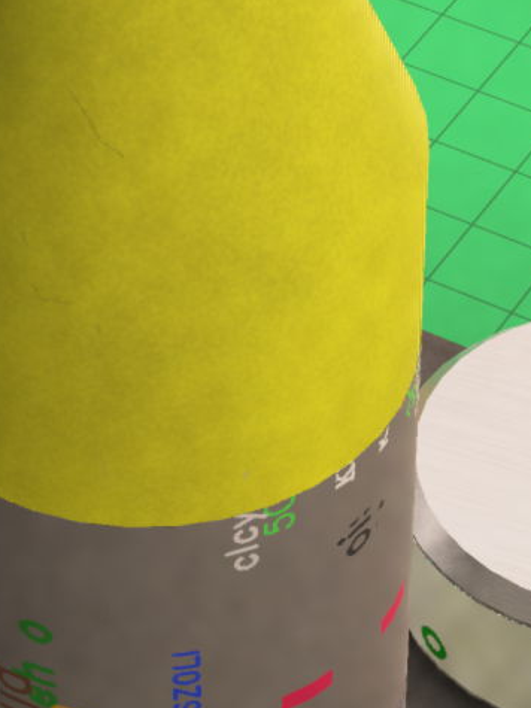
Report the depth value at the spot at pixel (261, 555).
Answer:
Looks like 0.442 m.
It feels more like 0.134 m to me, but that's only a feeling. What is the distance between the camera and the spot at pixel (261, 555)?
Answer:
It's about 0.442 m away.
